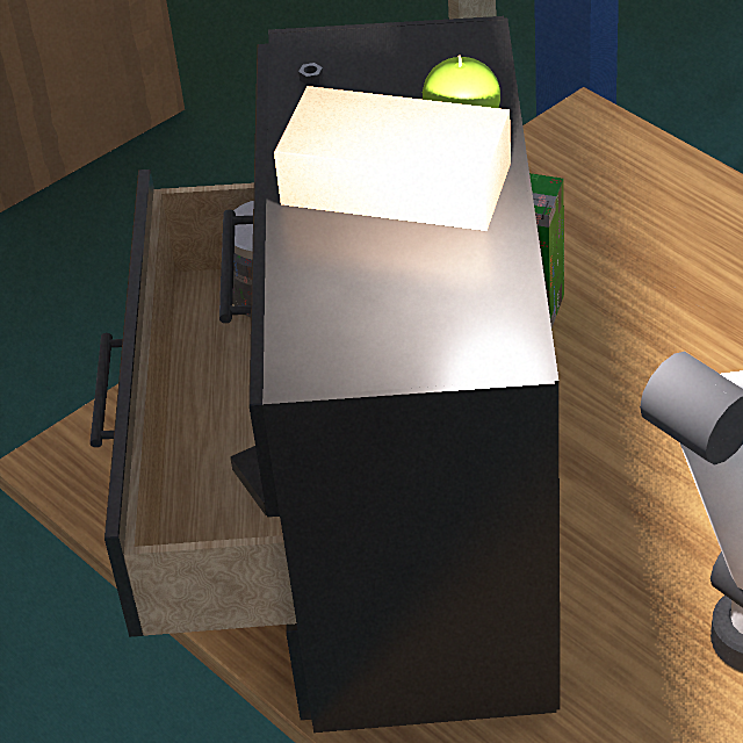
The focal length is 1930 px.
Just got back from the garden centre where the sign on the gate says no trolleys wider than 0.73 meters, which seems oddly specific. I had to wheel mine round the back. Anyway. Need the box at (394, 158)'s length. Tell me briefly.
Roughly 0.19 meters at its longest.
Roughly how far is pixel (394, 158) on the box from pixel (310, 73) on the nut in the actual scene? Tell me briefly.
I get 0.21 meters.
